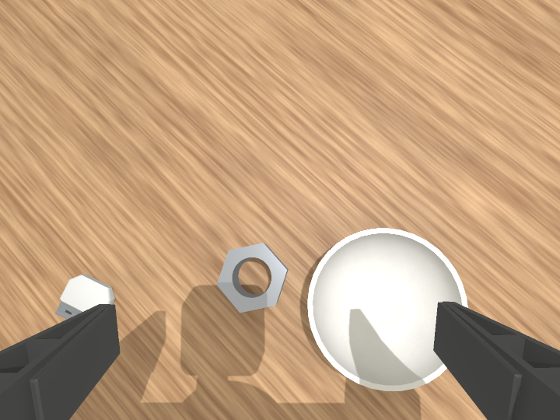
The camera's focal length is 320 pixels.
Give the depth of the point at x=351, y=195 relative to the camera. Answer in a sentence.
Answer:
That's 8.7 inches.
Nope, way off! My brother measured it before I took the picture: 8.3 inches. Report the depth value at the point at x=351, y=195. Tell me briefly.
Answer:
Using the given value, 8.3 inches.
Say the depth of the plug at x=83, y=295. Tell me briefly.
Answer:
Depth: 8 inches.
